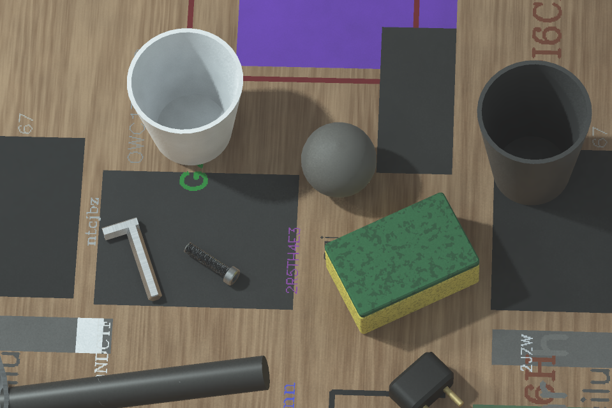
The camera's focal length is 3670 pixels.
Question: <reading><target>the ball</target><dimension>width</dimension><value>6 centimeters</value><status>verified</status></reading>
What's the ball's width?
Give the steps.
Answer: Physical size = 6.0 cm (from the question)
So the width is 6.0 cm.
